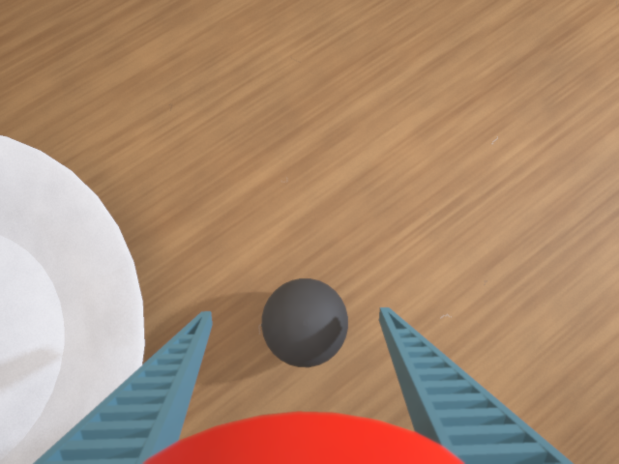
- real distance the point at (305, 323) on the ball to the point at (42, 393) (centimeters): 13.4
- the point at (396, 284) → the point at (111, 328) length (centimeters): 14
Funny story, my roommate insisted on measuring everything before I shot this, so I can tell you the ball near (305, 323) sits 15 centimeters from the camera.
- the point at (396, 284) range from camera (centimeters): 19.4
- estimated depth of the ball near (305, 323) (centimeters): 15
